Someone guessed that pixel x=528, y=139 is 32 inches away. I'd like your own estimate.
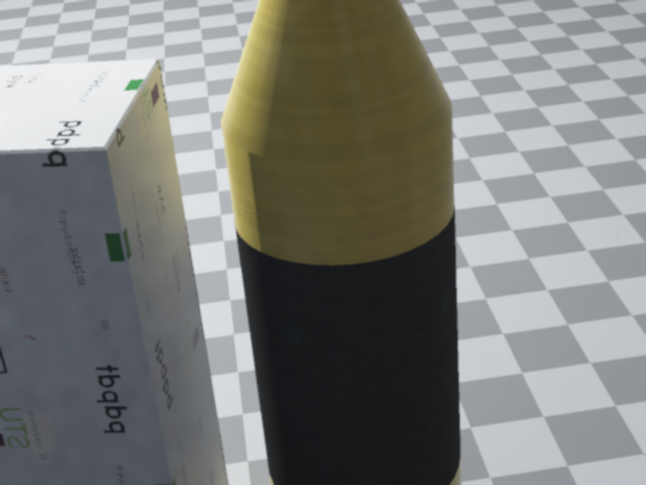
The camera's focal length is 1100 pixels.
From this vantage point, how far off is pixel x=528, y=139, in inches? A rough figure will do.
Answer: 30 inches
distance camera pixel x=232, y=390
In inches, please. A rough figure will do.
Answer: 21 inches
